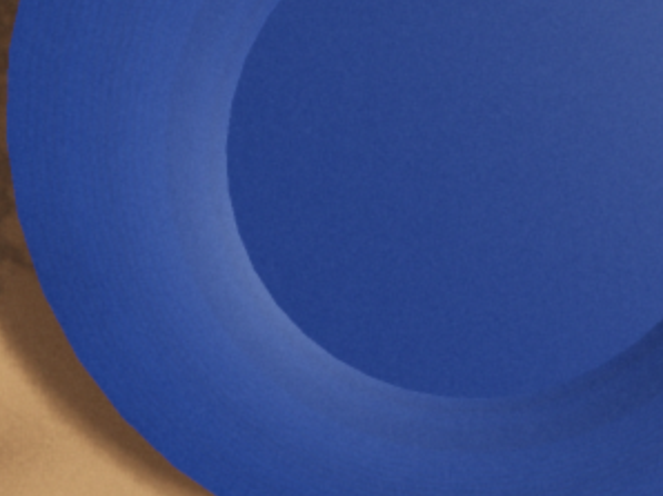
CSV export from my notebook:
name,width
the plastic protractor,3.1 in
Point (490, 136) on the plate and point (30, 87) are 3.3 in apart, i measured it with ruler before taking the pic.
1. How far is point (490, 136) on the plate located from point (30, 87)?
In the real scene, point (490, 136) on the plate and point (30, 87) are separated by 3.3 in, point to point.
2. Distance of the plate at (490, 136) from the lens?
The z-distance from the camera to the plate at (490, 136) is 6.7 in.
